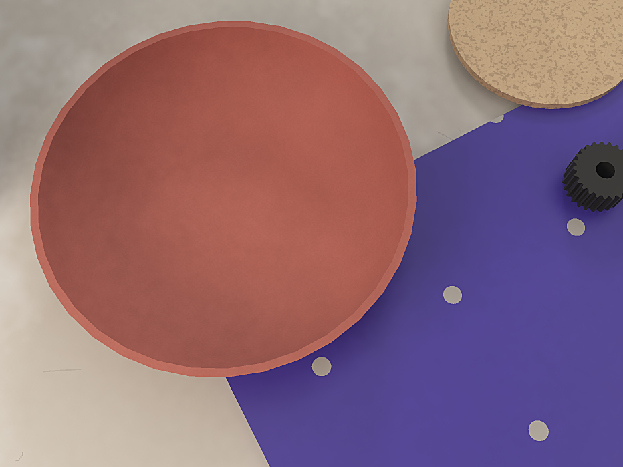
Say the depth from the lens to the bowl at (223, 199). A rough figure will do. 30 centimeters
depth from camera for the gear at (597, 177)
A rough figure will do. 29 centimeters
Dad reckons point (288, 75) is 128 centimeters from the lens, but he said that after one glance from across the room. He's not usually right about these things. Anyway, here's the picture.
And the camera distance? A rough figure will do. 30 centimeters
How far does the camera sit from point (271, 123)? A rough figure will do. 31 centimeters
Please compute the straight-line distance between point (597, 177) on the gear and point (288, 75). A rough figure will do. 13 centimeters
